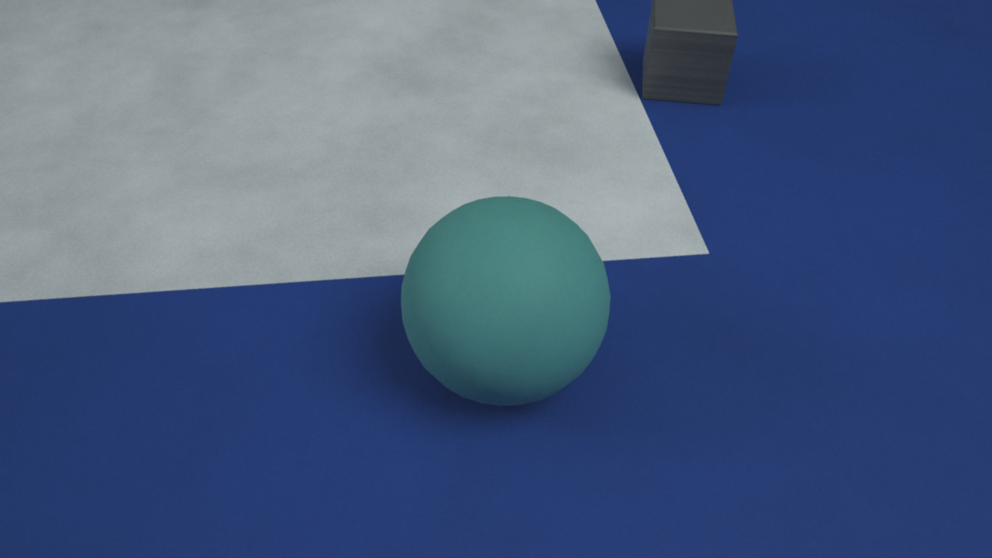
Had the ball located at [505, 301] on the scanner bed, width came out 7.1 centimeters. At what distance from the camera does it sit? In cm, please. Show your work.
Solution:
Actual span ~ 7.1 cm (your figure)
Opposite edges: (419, 243), (592, 358)
Span in the image = sqrt((592 - 419)**2 + (358 - 243)**2) = 208 px
Focal length ~ 820 px
Depth = focal length * actual span / span in the image = 820 * 7.1 / 208 = 28.0 cm
